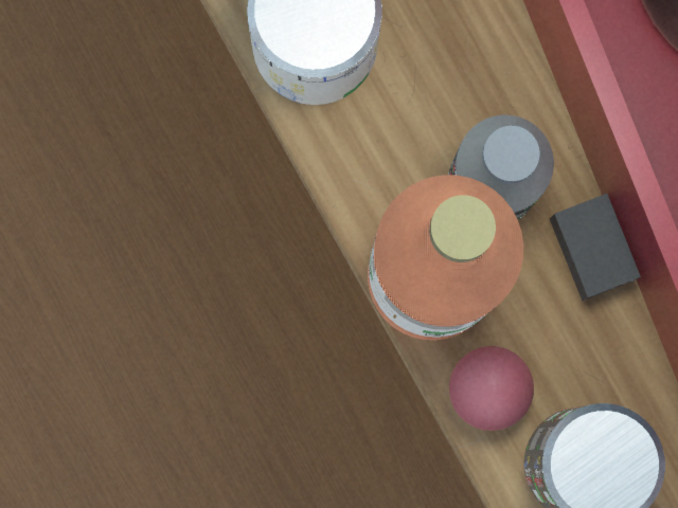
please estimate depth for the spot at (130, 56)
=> about 216 cm
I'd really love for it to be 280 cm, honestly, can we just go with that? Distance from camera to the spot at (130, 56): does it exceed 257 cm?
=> no
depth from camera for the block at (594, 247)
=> about 136.1 cm
